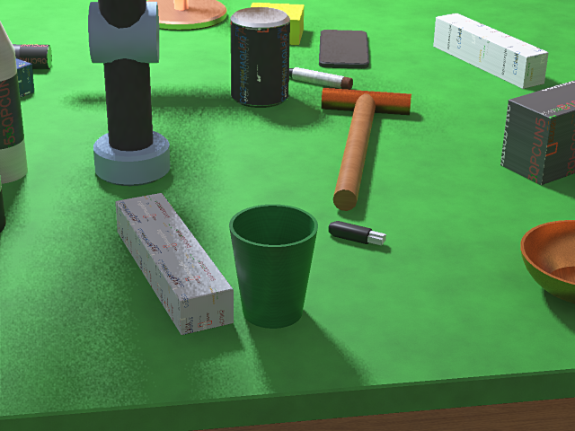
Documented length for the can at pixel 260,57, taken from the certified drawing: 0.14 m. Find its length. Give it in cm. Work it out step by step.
Physical size ≈ 14.0 cm, as given
Answer: 14.0 cm
